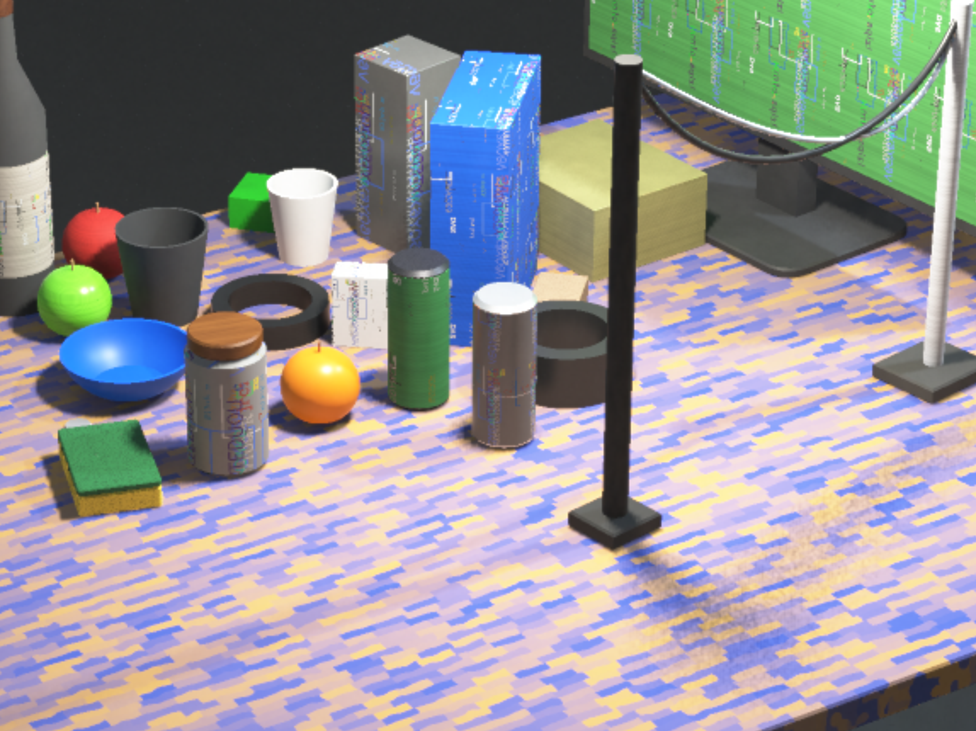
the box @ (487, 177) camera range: 2.73 m
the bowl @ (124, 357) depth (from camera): 2.8 m
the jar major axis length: 0.14 m
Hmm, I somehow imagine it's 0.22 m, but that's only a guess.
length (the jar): 0.14 m
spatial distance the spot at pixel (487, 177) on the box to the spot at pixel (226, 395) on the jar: 0.33 m
